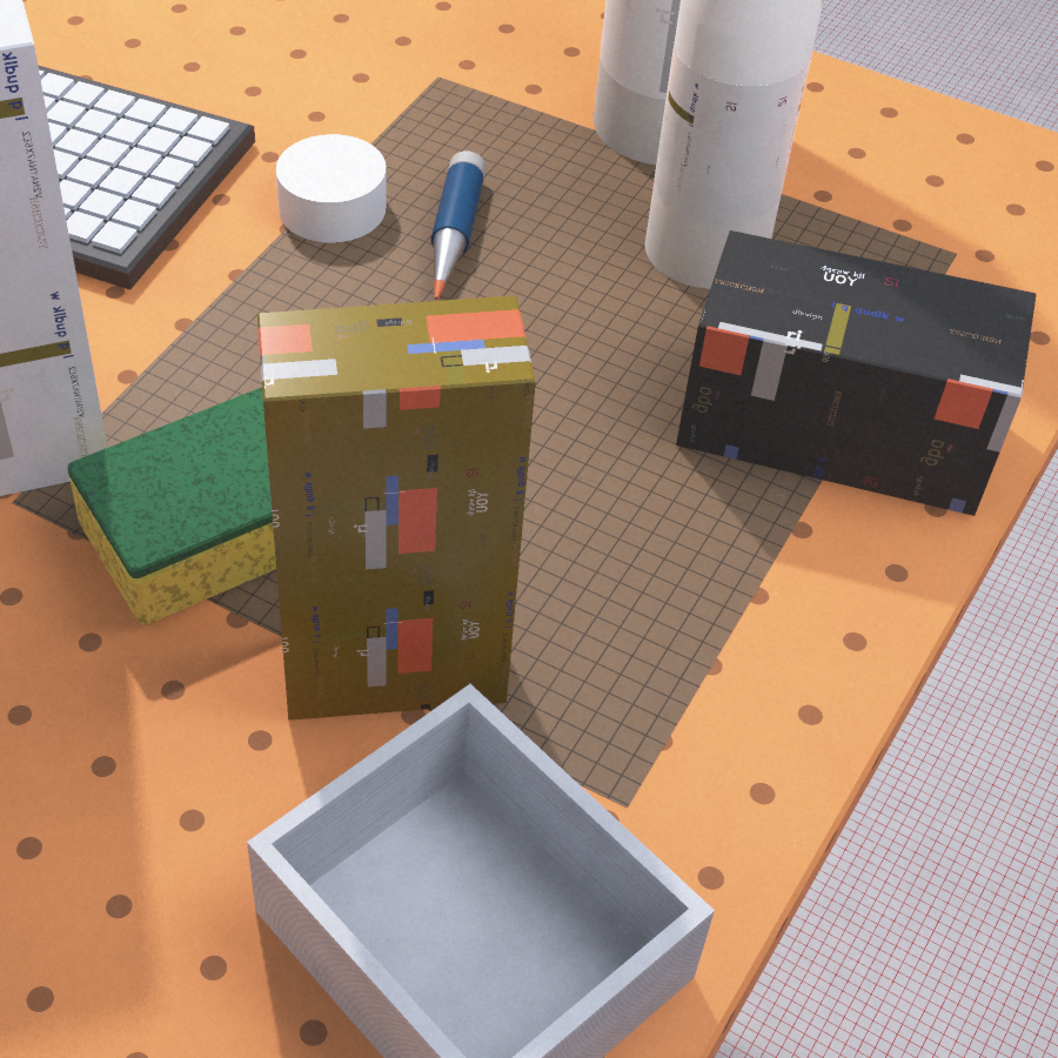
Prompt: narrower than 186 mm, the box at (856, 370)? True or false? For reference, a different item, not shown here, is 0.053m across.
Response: True.

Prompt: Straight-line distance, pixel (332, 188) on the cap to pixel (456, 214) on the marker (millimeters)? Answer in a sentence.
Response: In the real scene, pixel (332, 188) on the cap and pixel (456, 214) on the marker are separated by 63 mm, point to point.

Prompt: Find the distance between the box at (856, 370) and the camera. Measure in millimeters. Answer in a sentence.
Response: The distance between the lens and the box at (856, 370) is 684 mm.

